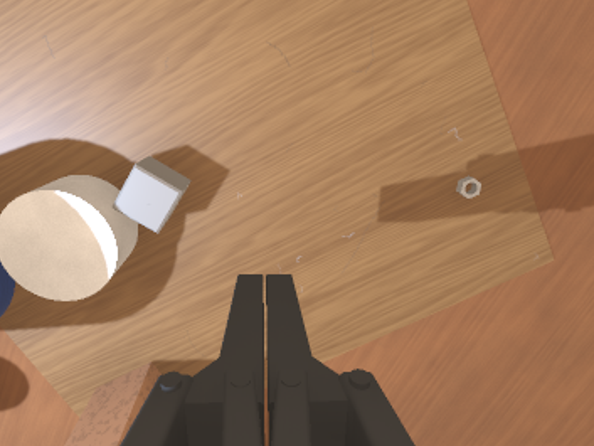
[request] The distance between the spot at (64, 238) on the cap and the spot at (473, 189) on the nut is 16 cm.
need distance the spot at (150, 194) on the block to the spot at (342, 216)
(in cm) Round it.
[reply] approx. 8 cm
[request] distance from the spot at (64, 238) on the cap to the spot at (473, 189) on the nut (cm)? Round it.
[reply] 16 cm
